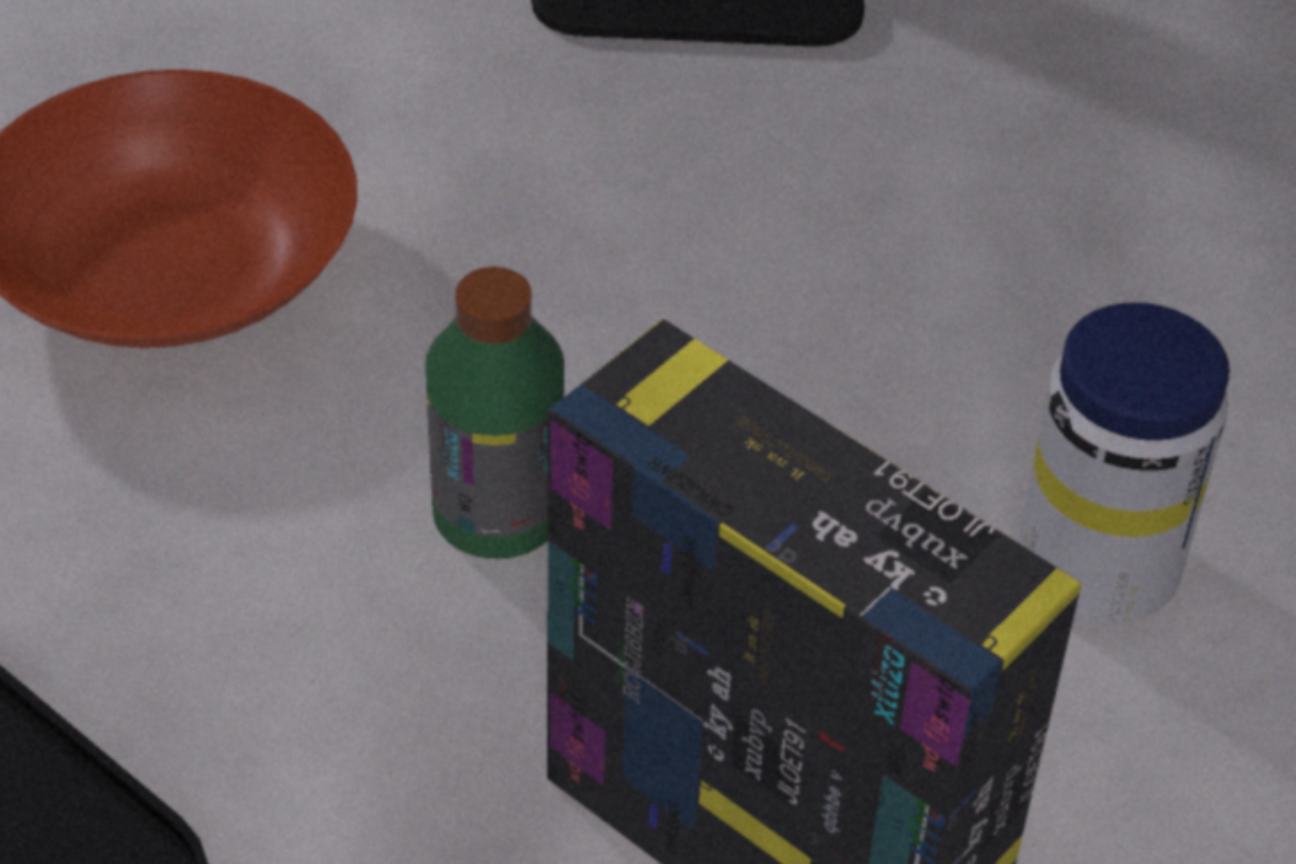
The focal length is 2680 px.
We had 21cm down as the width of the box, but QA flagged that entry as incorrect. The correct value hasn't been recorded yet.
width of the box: 20cm
